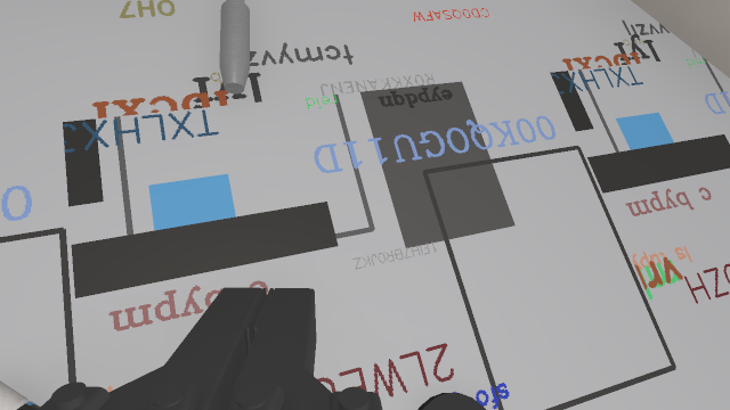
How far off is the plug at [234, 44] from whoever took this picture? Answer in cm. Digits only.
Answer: 13
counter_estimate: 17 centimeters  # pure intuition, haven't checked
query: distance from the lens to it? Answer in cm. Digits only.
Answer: 13
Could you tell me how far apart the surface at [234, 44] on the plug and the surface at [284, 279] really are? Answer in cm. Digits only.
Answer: 7
